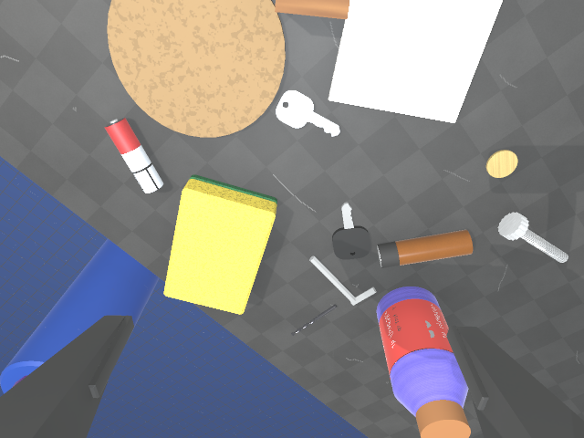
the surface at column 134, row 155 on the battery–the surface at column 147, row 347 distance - 1220 millimetres
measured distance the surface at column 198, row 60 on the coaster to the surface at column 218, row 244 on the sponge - 120 millimetres
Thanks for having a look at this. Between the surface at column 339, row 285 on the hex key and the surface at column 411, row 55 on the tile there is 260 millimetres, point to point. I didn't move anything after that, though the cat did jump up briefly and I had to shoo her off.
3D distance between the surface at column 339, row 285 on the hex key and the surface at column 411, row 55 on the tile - 260 millimetres
